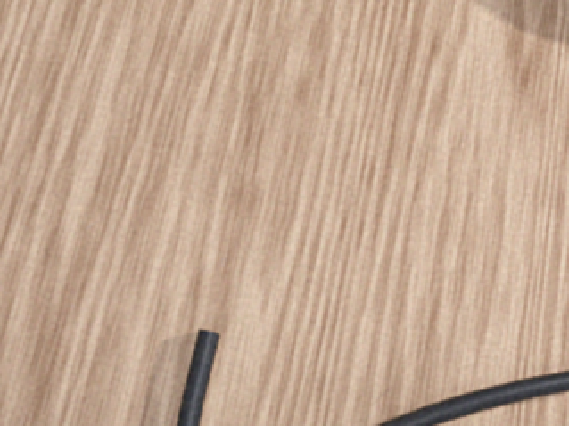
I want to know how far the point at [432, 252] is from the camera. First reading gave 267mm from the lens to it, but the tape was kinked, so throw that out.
Estimated at 230mm.
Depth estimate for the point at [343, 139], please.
Somewhere near 230mm.
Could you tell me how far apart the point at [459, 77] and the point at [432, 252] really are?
Somewhere around 64mm.
